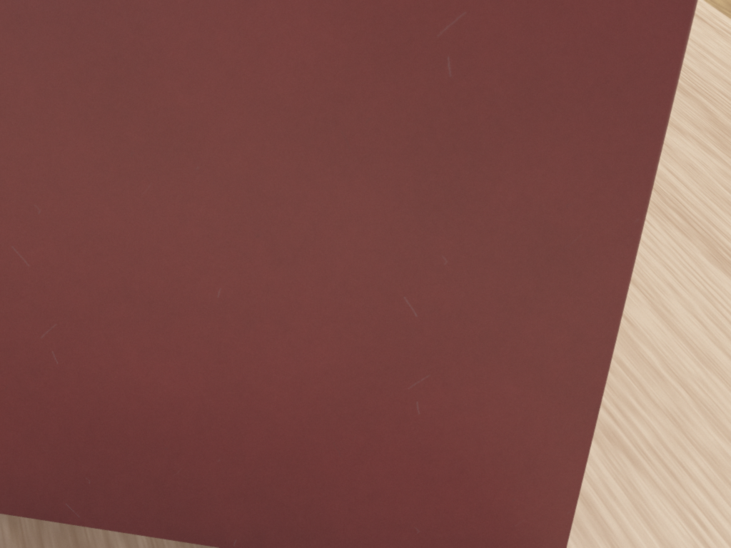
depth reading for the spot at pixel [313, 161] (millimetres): 169
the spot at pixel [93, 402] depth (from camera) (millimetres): 212
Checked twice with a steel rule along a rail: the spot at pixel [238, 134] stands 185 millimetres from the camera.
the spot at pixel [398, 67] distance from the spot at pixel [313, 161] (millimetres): 24
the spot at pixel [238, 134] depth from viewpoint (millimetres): 185
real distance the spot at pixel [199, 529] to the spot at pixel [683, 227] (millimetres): 198
